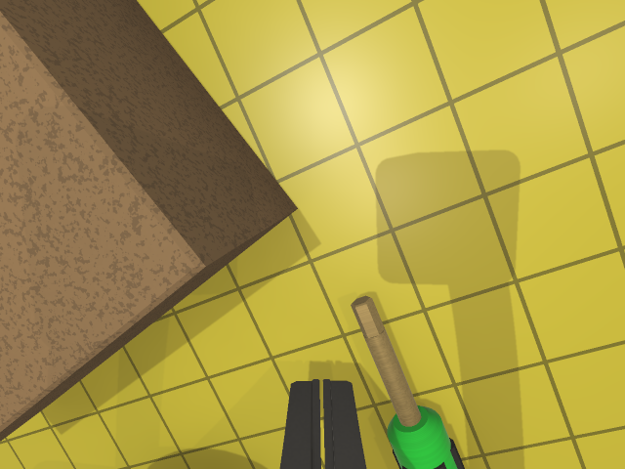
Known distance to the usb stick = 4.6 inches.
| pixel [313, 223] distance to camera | 4 inches. |
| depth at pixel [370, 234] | 3.9 inches. |
